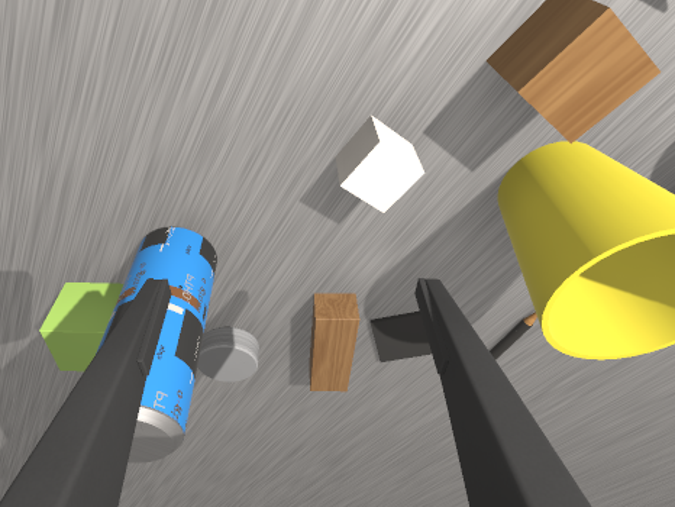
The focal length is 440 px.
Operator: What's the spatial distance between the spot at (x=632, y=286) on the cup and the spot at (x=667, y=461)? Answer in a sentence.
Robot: The Euclidean distance from the spot at (x=632, y=286) on the cup to the spot at (x=667, y=461) measures 45.1 centimetres.
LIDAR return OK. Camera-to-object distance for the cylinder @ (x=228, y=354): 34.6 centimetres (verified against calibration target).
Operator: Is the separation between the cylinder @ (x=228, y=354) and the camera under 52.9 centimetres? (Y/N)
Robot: Y
